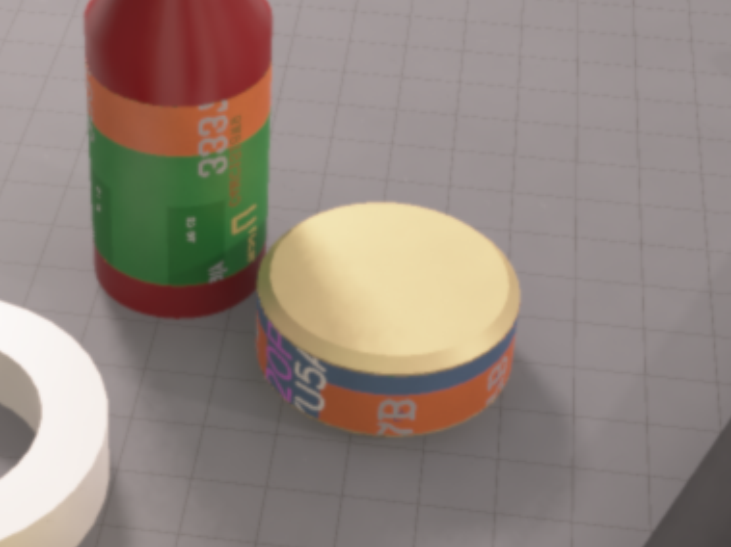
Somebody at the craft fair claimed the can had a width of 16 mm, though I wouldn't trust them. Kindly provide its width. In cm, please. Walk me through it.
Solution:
Depth: about 61.1 cm
Edges: (257, 319), (515, 319)
Span in the image = 515 - 257 = 258 px
Focal length: about 1920 px
Physical span = depth * span in the image / focal length = 61.1 * 258 / 1920 = 8.2 cm
